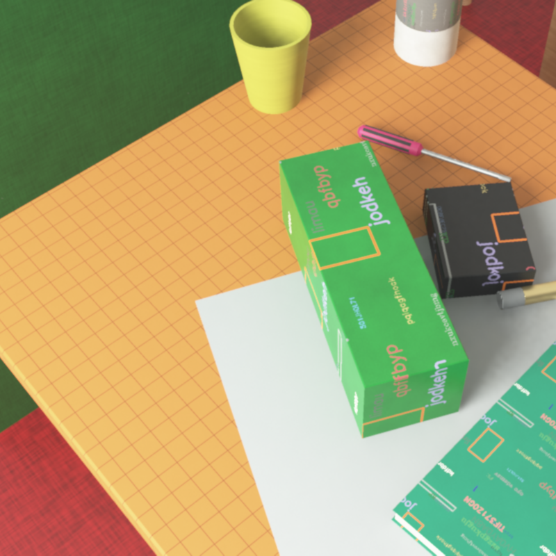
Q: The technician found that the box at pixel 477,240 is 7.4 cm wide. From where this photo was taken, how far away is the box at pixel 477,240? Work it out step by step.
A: Actual size = 7.4 cm, as given
Edges: (430, 247), (523, 228)
Size in the image = √((523 − 430)² + (247 − 228)²) = 95 px
Focal length ≈ 980 px
Depth = focal length × actual size / size in the image = 980 × 7.4 / 95 = 76.3 cm
